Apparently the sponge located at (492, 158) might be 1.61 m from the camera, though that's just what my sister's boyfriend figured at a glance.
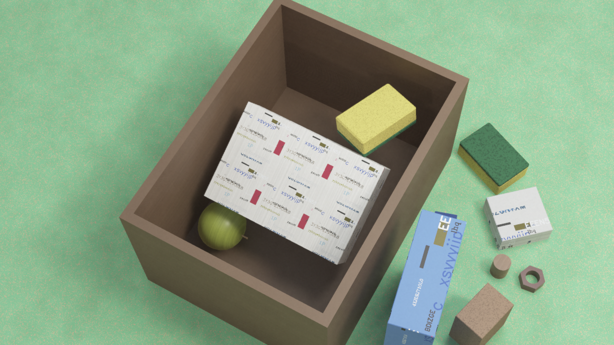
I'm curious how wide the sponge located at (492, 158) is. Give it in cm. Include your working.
Depth ≈ 144.7 cm
Edges: (476, 173), (509, 143)
Apparent span = √((509 − 476)² + (173 − 143)²) = 45 px
Focal length ≈ 950 px
Real span = depth × apparent span ÷ focal length = 144.7 × 45 ÷ 950 = 6.9 cm
